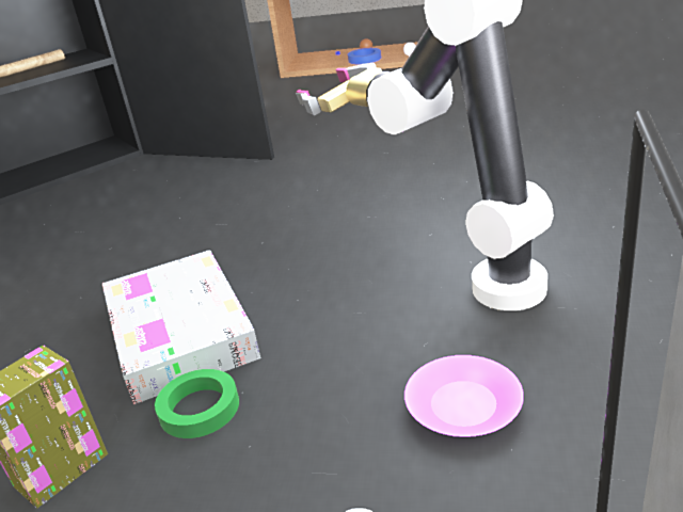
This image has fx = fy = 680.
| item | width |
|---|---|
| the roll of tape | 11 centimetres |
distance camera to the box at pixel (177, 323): 106.1 centimetres
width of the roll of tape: 11 centimetres
